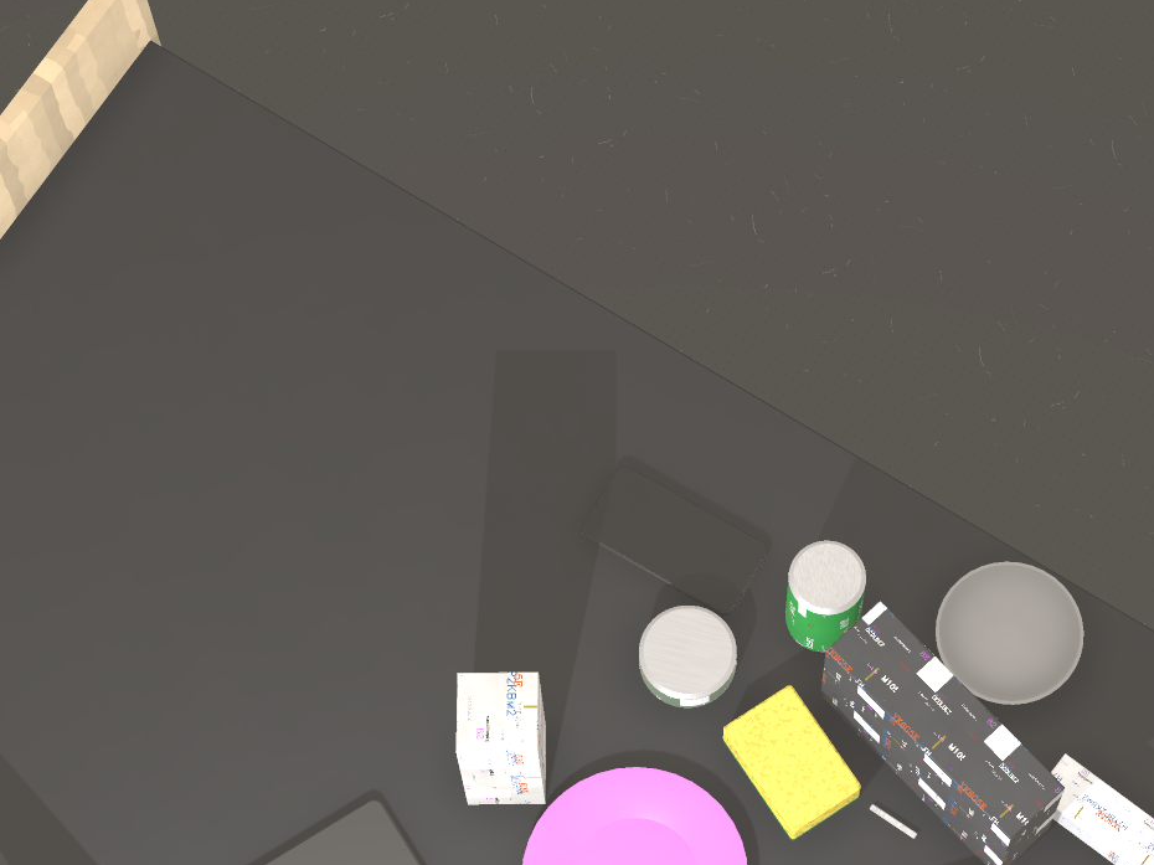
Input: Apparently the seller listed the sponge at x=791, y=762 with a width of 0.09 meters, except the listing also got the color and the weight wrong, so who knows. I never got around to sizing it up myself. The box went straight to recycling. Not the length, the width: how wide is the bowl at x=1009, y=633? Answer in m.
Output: About 0.13 meters
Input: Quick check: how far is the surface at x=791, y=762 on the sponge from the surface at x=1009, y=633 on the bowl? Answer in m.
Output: About 0.23 meters
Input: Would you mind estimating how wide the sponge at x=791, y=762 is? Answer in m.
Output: About 0.08 meters
